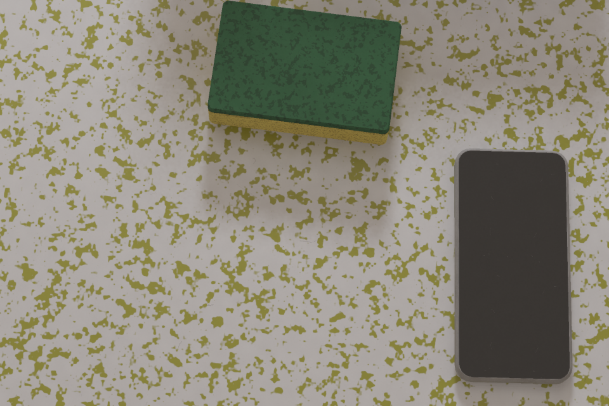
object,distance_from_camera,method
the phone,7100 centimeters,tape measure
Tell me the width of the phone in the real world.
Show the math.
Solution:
7100 centimeters can't be right, so I'll go by the picture.
Distance from the camera ≈ 99.0 cm
Edge pixels: (454, 267), (570, 265)
Size in pixels = √((570 − 454)² + (267 − 265)²) = 116 px
Focal length ≈ 1610 px
Physical size = distance from the camera × size in pixels / focal length = 99.0 × 116 / 1610 = 7.1 cm
